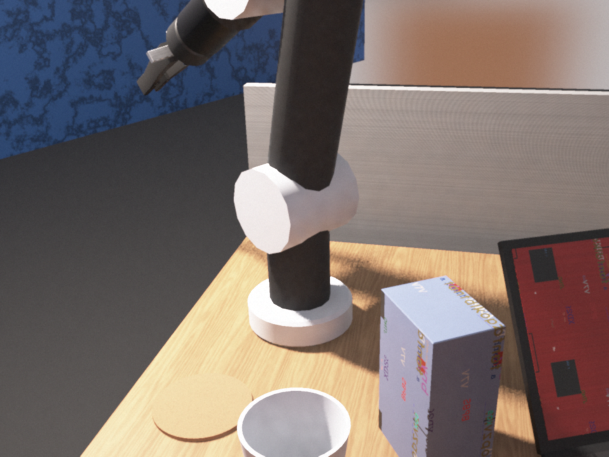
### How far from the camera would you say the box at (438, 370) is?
approximately 516 millimetres

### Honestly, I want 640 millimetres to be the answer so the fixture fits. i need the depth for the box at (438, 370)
approximately 516 millimetres

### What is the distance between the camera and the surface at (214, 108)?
approximately 4448 millimetres

